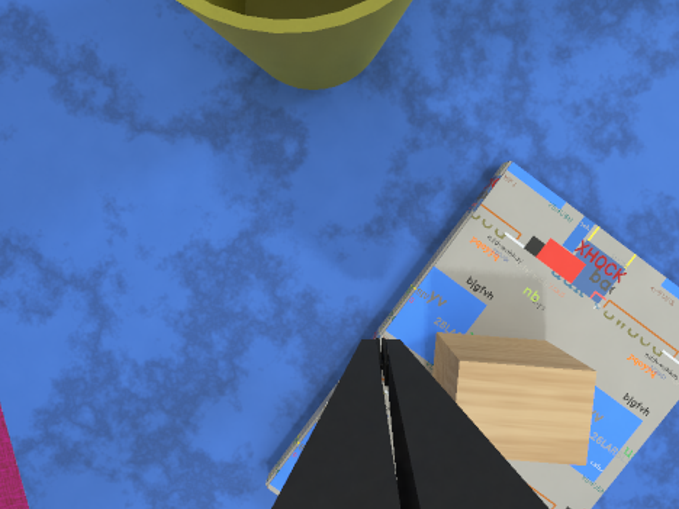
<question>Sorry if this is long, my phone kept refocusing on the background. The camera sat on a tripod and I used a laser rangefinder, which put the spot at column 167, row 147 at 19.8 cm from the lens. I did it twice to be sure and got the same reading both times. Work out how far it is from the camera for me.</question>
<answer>No need to estimate: it's 19.8 cm.</answer>
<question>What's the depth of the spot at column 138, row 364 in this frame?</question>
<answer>Depth: 20.6 cm.</answer>
